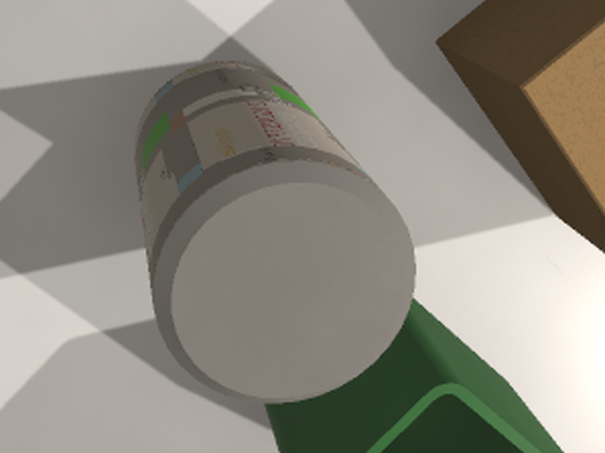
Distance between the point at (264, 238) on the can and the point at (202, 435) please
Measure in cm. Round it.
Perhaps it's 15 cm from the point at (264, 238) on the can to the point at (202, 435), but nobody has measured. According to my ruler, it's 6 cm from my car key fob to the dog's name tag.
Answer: In the real scene, the point at (264, 238) on the can and the point at (202, 435) are separated by 19 cm, point to point.
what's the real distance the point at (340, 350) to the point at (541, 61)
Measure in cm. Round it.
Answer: Measured in 3D, the distance from the point at (340, 350) to the point at (541, 61) is 11 cm.
